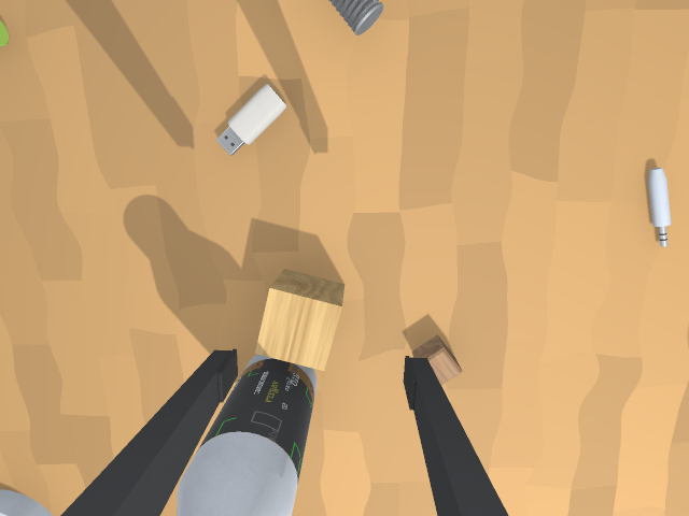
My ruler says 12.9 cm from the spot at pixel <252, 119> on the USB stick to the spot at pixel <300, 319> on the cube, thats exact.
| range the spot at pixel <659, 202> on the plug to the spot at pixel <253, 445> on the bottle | 28.3 cm. |
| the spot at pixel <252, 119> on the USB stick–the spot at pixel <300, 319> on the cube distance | 12.9 cm. |
